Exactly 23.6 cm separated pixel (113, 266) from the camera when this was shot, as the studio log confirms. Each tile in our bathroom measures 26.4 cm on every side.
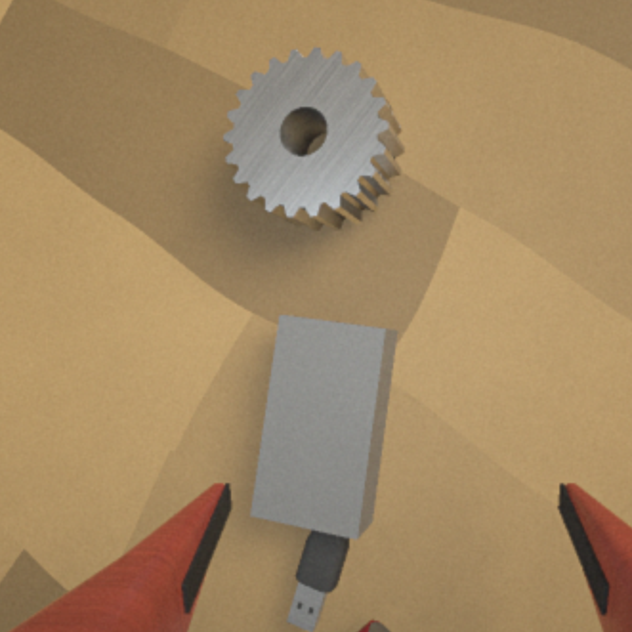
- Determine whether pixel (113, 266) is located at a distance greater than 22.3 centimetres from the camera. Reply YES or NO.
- YES
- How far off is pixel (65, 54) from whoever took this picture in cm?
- approx. 24.8 centimetres
